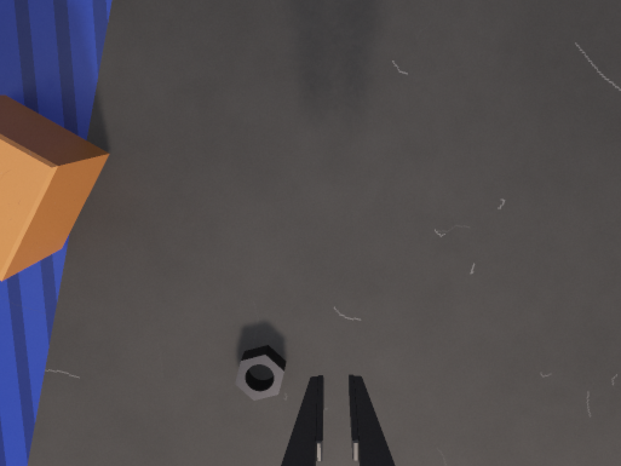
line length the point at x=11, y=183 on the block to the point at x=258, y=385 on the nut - 12.9 cm
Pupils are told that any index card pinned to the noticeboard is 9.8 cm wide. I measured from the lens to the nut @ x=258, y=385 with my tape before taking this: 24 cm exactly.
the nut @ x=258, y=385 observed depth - 24 cm
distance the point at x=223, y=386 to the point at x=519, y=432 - 12.8 cm
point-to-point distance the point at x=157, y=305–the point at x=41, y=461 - 9 cm
